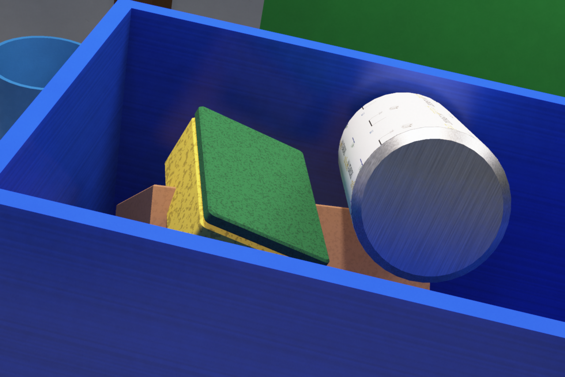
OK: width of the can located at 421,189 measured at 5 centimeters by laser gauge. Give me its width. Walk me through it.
Actual size = 5.0 cm (from the question)
There's nothing to calculate: the width is 5.0 cm.
